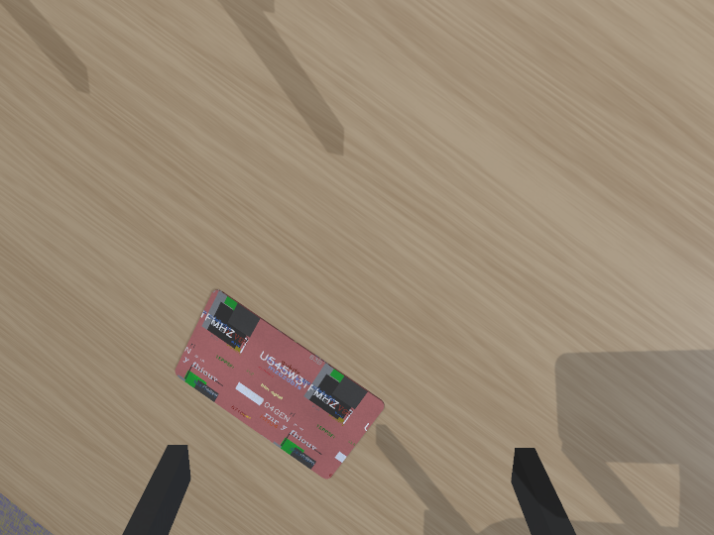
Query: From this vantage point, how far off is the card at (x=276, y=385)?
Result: 246 mm
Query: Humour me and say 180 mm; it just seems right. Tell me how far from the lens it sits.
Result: 246 mm
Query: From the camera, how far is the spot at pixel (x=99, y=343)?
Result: 270 mm
